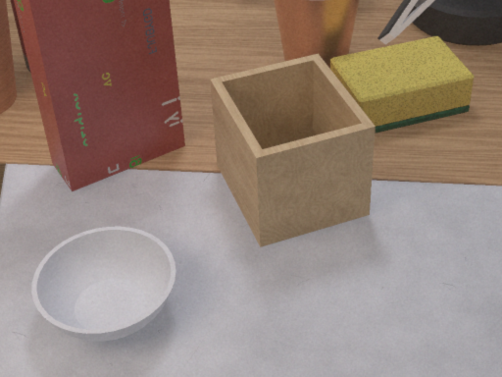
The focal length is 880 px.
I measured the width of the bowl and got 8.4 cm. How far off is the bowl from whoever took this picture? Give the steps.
True span = 8.4 cm (as stated)
Edge pixels: (32, 284), (173, 284)
Span in the image = 173 - 32 = 141 px
Distance = focal length * true span / span in the image = 880 * 8.4 / 141 = 52.4 cm
